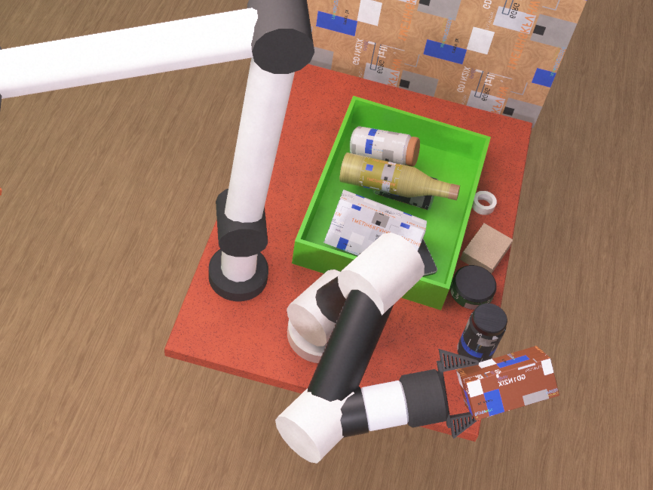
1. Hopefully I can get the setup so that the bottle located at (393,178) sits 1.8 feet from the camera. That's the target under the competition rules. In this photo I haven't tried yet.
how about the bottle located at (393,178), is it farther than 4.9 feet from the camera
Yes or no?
yes
